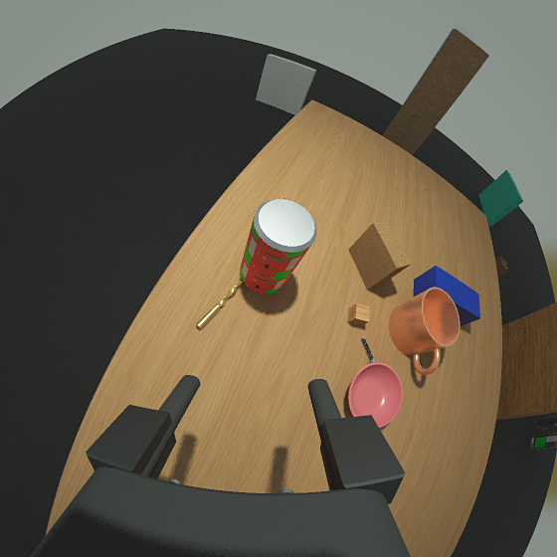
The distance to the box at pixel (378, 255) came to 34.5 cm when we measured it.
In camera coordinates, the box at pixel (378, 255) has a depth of 34.5 cm.
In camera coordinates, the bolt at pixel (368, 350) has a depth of 33.7 cm.
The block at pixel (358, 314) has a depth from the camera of 33.6 cm.
